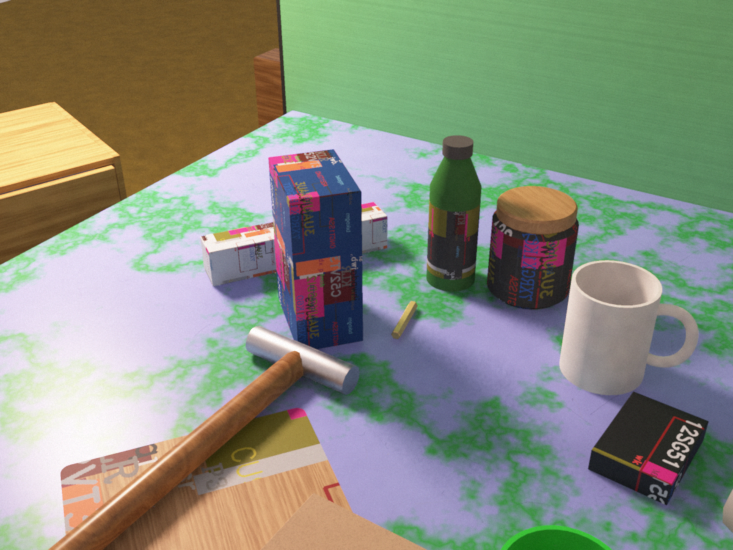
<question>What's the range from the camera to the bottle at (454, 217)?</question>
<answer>approximately 830 mm</answer>
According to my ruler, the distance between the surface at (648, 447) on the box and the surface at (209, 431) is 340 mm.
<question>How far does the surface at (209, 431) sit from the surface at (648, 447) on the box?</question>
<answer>340 mm</answer>
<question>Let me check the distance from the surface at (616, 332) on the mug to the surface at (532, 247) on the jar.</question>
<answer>approximately 135 mm</answer>
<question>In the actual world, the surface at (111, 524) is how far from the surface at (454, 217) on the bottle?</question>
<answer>approximately 423 mm</answer>
